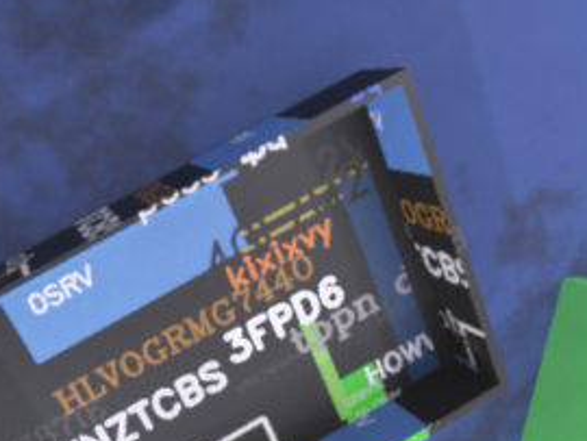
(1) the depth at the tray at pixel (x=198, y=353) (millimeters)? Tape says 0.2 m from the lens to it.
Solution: The stated value is 200 millimeters.
